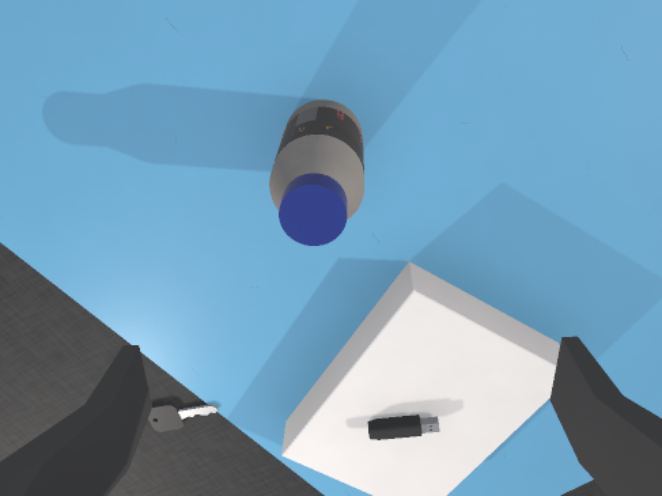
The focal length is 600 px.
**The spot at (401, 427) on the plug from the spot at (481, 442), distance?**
~6.4 cm

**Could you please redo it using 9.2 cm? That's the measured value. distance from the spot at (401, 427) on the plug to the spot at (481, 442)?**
9.2 cm

